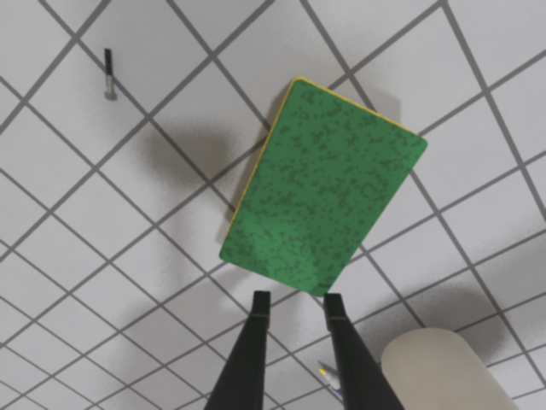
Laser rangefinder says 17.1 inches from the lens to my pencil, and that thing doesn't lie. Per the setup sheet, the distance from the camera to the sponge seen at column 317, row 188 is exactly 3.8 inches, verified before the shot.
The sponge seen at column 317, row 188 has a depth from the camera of 3.8 inches.
